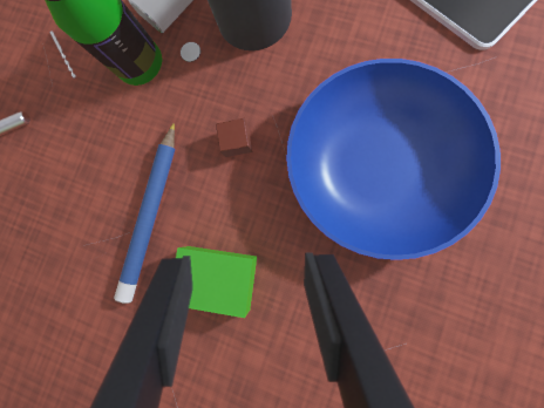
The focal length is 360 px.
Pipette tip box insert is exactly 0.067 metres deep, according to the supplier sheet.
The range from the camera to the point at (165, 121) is 0.301 metres.
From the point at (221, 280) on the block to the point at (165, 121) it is 0.144 metres.
